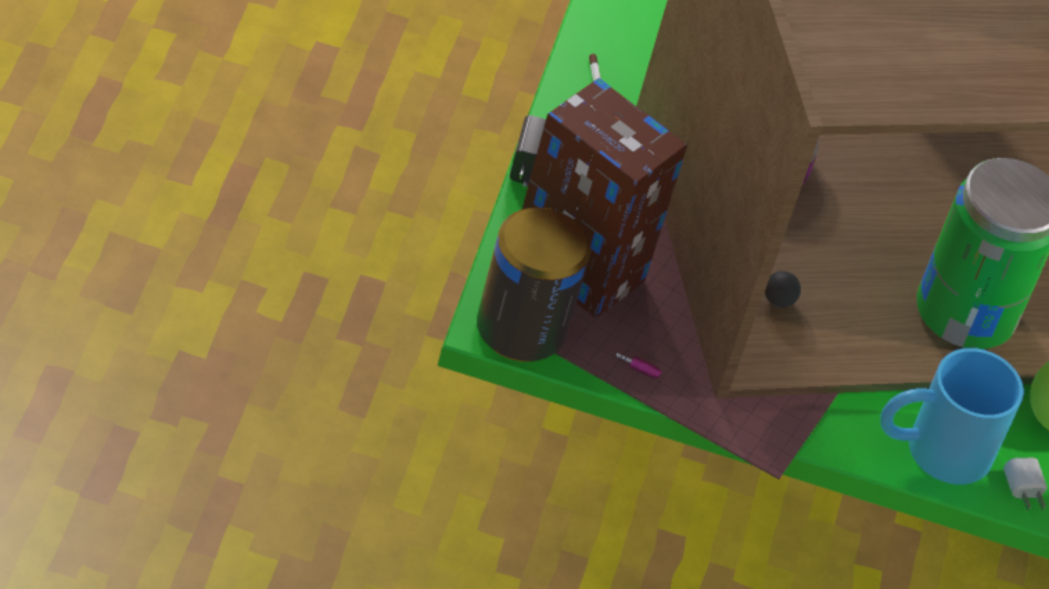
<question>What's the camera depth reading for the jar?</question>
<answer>2.68 metres.</answer>
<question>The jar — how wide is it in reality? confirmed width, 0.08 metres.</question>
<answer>0.08 metres.</answer>
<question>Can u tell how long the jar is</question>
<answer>0.15 metres.</answer>
